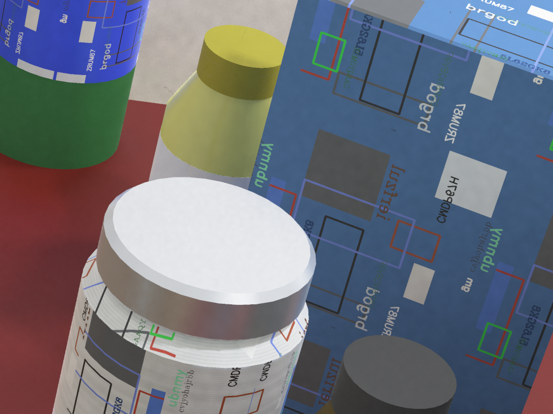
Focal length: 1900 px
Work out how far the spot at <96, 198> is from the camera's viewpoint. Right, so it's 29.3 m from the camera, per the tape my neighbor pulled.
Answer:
I think there's been a mix-up: it looks like 29.3 inches, not 29.3 m.
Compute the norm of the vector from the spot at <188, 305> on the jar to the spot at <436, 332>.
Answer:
That's roughly 5.4 inches.
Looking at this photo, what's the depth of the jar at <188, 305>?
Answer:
About 18.4 inches from the camera.
